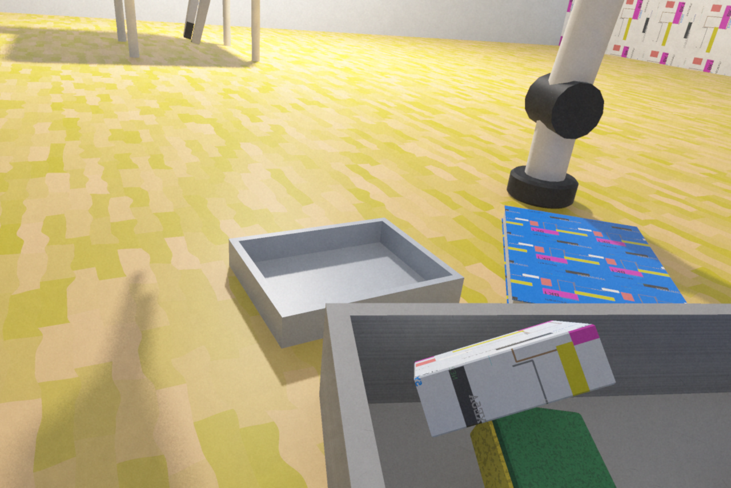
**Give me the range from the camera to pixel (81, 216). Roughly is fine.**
About 58cm.

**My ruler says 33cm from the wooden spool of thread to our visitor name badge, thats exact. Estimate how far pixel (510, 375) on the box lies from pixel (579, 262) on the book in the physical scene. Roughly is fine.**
About 35cm.

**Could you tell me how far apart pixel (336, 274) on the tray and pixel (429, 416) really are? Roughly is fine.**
About 28cm.

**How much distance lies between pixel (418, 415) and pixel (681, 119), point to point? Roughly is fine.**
About 155cm.

